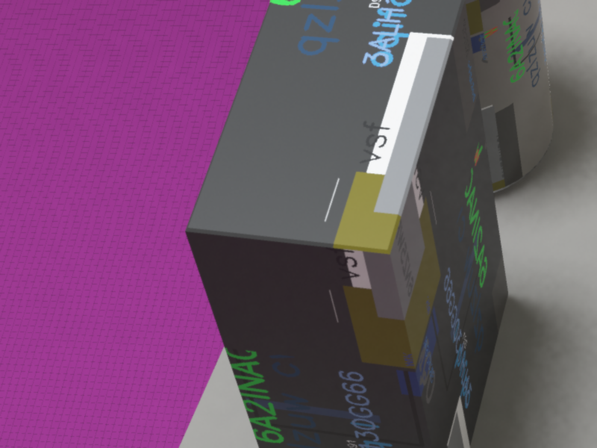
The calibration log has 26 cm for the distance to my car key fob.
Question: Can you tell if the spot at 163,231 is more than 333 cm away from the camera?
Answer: no

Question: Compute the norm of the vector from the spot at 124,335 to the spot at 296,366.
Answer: 165 cm

